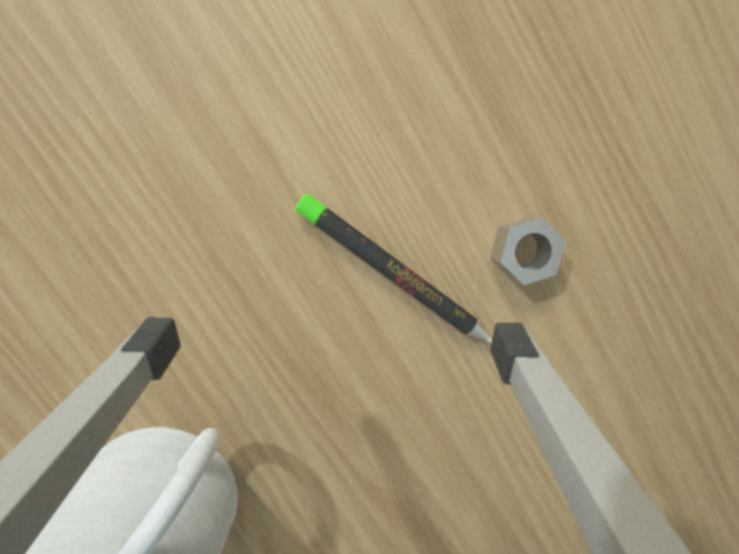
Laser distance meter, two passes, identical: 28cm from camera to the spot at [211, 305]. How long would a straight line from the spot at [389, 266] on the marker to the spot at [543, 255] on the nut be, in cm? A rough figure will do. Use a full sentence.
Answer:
Going straight from the spot at [389, 266] on the marker to the spot at [543, 255] on the nut covers 11cm.
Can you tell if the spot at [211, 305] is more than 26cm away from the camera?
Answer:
yep
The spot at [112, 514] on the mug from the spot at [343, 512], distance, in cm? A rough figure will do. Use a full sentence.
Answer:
Measured point to point, the spot at [112, 514] on the mug and the spot at [343, 512] are 16cm apart.
